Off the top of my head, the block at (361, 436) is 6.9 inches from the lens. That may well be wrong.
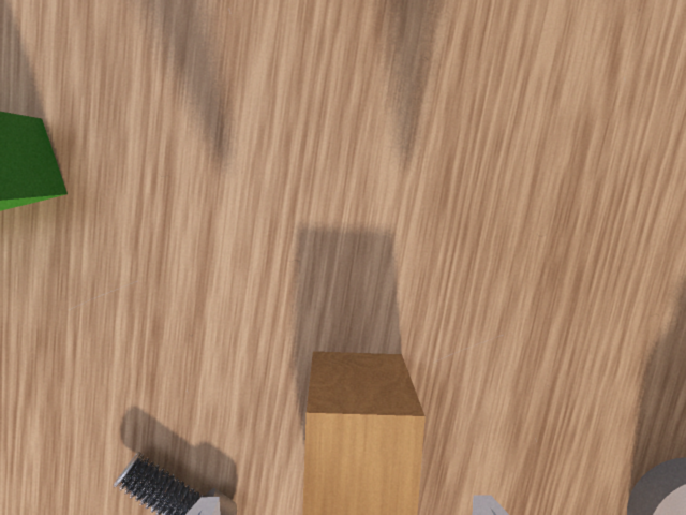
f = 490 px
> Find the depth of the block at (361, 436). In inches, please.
6.1 inches from the camera.
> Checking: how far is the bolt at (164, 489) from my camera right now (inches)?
Approximately 7.7 inches.
